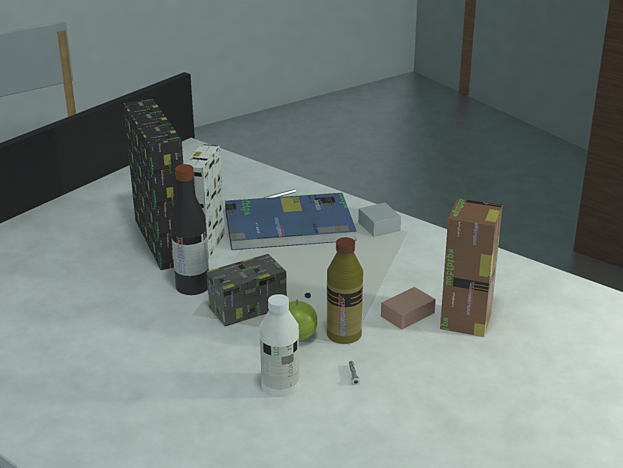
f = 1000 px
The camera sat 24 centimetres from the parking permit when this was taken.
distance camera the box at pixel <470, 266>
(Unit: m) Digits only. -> 1.58
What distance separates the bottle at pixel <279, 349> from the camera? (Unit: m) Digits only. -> 1.45
